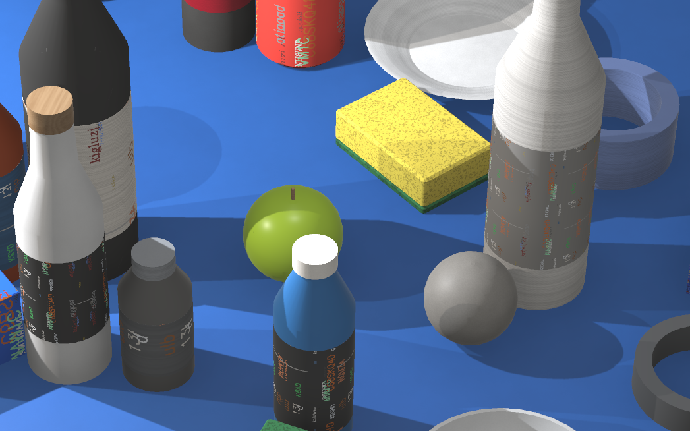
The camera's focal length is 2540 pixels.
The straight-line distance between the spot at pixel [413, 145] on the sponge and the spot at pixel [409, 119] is 0.1 feet.
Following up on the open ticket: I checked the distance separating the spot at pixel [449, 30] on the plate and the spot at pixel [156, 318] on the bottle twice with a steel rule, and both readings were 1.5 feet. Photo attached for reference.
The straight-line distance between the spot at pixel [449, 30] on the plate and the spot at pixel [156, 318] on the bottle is 1.5 feet.
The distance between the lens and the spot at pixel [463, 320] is 5.6 feet.
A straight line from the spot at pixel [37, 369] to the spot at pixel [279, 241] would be 0.6 feet long.
